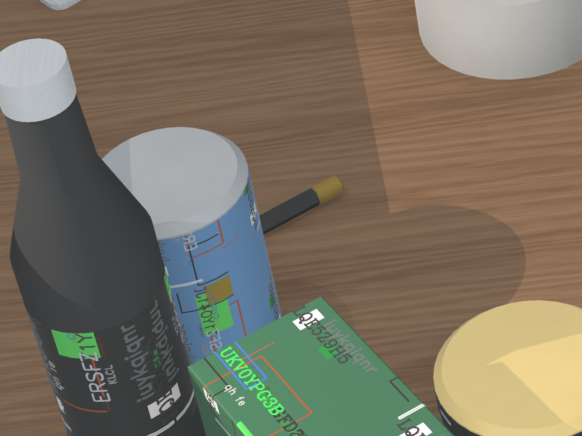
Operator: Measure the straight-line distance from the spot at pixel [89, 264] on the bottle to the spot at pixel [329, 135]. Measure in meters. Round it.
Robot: 0.3
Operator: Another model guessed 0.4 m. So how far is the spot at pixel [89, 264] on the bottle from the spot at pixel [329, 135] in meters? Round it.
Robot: 0.3
